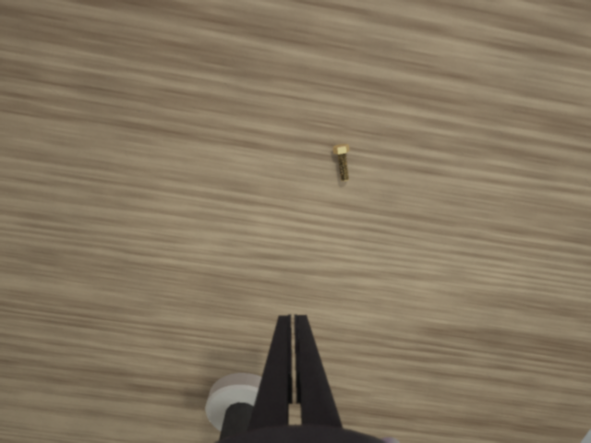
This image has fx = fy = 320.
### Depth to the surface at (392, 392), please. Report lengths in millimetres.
399mm.

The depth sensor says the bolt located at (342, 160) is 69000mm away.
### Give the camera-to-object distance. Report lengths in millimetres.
I think there's been a mix-up: it looks like 284mm, not 69000mm.

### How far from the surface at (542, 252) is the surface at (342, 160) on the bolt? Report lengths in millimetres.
228mm.

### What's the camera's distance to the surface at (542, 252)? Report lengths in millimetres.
325mm.

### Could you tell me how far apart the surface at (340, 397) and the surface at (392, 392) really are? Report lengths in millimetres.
65mm.

